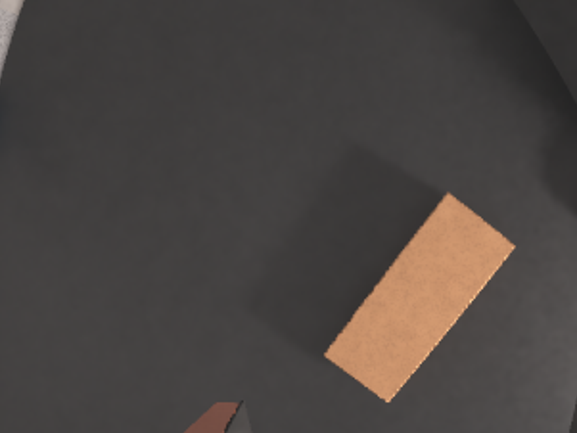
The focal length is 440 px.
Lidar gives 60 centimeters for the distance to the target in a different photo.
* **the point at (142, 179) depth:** 27.8 centimeters
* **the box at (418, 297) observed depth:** 20.1 centimeters
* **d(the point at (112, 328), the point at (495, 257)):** 25.3 centimeters
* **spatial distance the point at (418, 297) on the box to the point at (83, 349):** 24.9 centimeters
